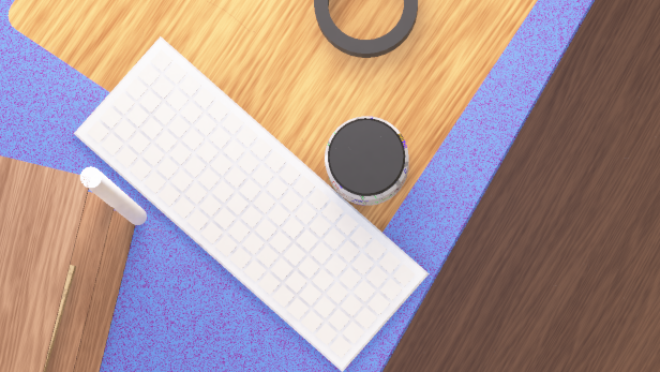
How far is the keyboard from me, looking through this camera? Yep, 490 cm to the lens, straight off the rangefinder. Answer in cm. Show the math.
Depth: about 490.0 cm (your figure)
No estimate is needed, so the answer is 490.0 cm.
